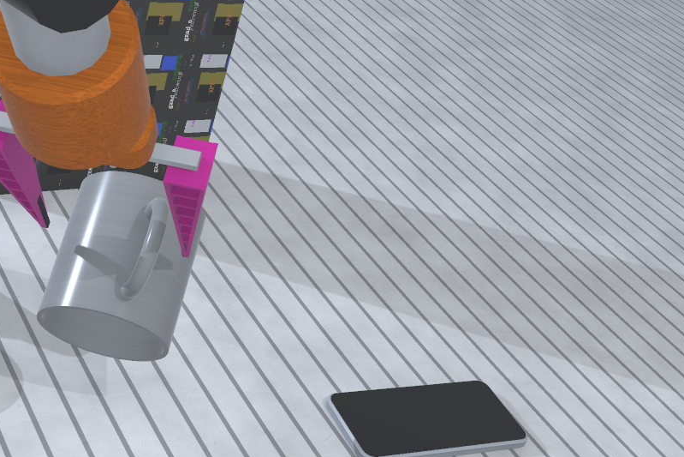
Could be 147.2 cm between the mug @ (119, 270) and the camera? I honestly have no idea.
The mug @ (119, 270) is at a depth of 71.3 cm.
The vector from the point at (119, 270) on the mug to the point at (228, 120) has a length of 54.8 cm.
